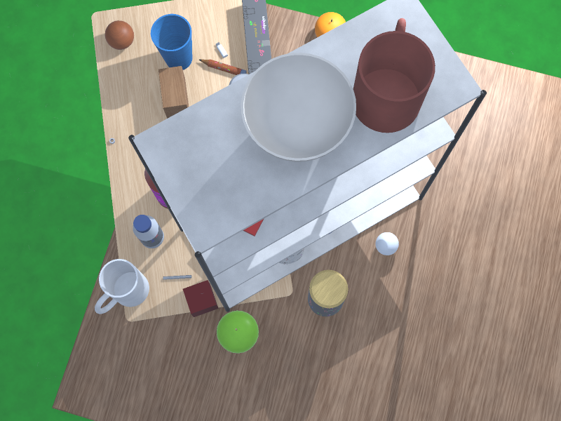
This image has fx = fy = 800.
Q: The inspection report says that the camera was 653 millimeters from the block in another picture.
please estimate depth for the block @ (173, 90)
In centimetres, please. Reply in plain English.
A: Measured from the camera, the block @ (173, 90) is 151.8 centimetres away.
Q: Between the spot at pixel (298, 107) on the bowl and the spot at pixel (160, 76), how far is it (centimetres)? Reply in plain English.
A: Measured point to point, the spot at pixel (298, 107) on the bowl and the spot at pixel (160, 76) are 57.7 centimetres apart.
